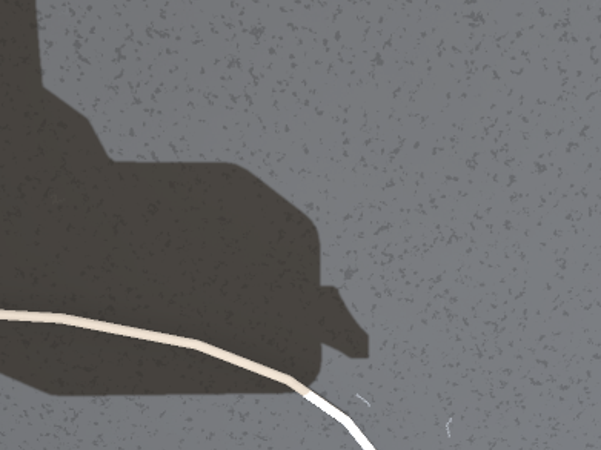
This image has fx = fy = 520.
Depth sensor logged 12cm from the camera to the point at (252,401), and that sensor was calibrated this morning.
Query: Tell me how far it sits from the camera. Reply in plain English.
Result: The depth of the point at (252,401) is 12cm.
